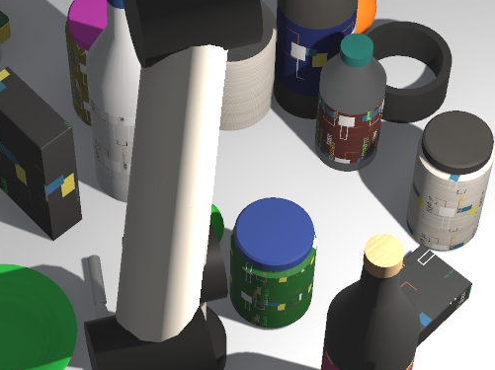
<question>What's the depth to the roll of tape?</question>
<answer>1.87 m</answer>
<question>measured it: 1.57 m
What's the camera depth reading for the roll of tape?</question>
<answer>1.57 m</answer>
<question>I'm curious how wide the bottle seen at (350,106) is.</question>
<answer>0.05 m</answer>
